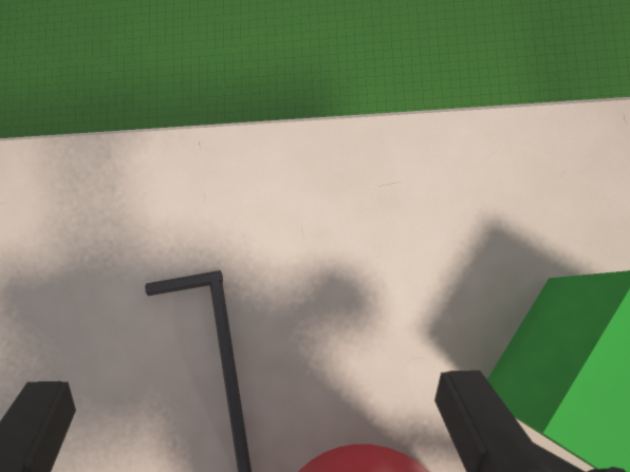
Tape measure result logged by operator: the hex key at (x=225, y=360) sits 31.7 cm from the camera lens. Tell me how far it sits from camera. According to the information above, 31.7 cm.
